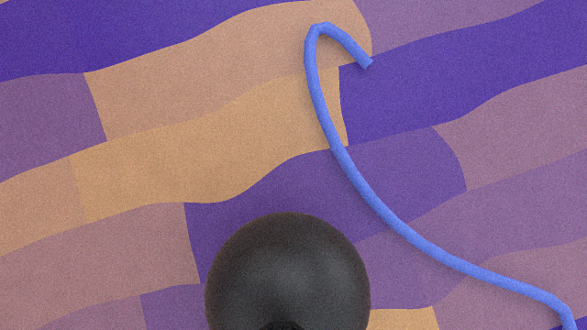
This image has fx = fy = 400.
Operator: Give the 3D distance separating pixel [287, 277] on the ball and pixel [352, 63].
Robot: approx 4.8 in
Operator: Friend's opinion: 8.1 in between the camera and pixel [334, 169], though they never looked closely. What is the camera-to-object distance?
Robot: About 8.2 in.
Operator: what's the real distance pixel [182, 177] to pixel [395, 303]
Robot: It's about 5.1 in.
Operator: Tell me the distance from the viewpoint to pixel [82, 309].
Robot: Around 7.9 in.
